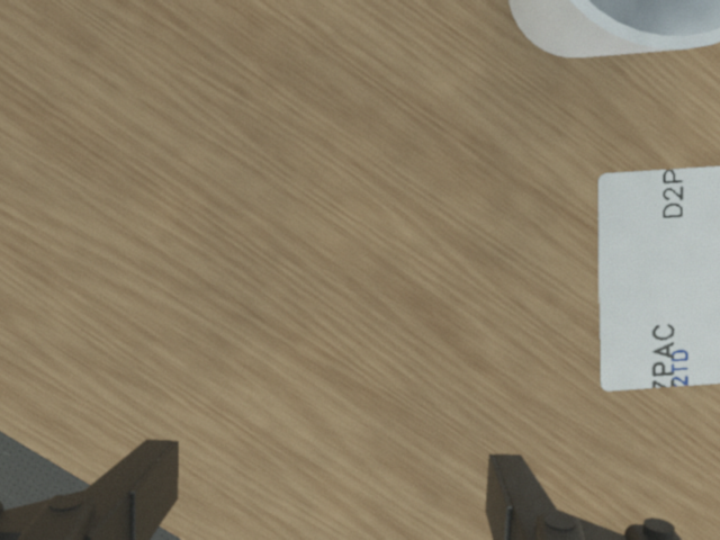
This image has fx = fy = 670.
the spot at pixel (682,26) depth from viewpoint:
186 millimeters
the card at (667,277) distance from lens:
254 millimeters
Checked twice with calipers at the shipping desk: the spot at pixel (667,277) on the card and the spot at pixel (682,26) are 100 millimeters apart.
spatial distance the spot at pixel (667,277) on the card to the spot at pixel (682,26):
100 millimeters
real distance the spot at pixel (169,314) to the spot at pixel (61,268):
42 millimeters
